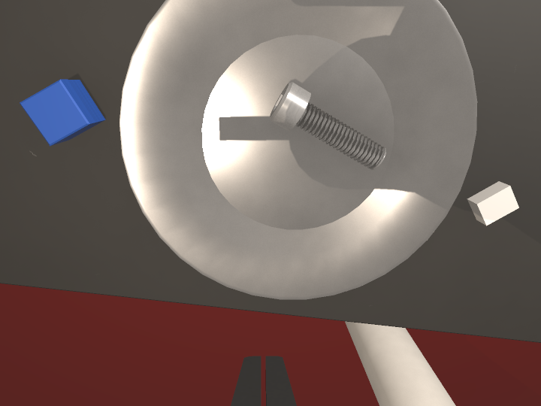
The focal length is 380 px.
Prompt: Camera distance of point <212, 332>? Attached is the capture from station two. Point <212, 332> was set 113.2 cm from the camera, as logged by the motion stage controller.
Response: The depth is 113.2 cm.

